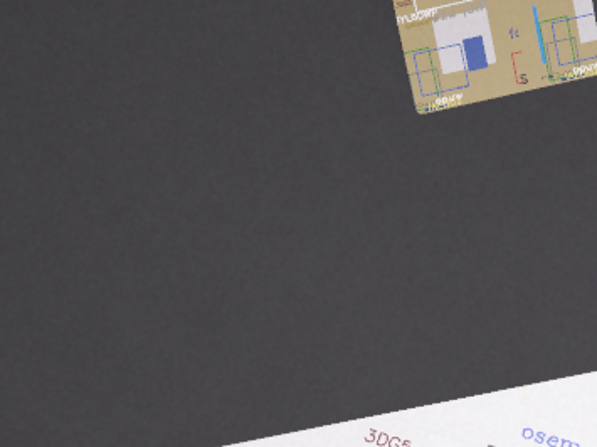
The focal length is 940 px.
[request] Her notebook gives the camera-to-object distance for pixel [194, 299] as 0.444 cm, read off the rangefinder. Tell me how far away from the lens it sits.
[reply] 0.444 cm can't be right. It looks like about 0.444 meters.
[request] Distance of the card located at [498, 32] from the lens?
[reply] 0.415 meters.
